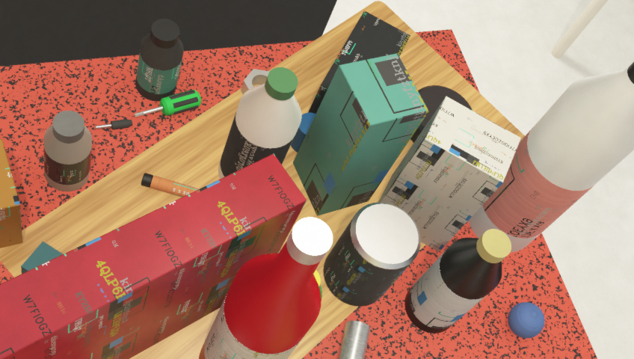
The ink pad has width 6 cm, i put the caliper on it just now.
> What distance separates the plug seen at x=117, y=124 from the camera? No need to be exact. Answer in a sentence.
I'd estimate 95 cm.
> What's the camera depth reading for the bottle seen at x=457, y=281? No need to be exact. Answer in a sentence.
That's 84 cm.
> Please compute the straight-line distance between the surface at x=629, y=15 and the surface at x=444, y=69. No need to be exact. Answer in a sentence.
They're about 134 cm apart.
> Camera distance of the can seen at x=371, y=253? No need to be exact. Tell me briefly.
Roughly 84 cm from the viewpoint.
